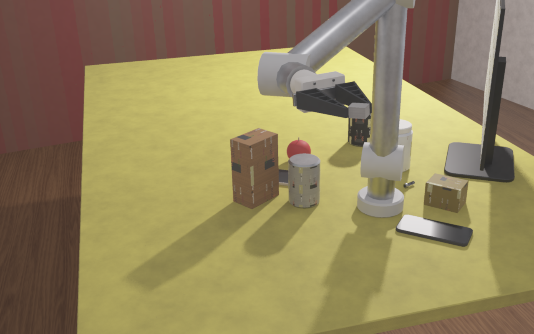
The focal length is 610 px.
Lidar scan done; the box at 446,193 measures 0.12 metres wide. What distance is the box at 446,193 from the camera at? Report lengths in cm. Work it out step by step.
Actual size = 12.0 cm (from the question)
Endpoints: (425, 188), (466, 197)
Size in the image = √((466 − 425)² + (197 − 188)²) = 42 px
Distance from the camera = focal length × actual size / size in the image = 610 × 12.0 / 42 = 174.3 cm
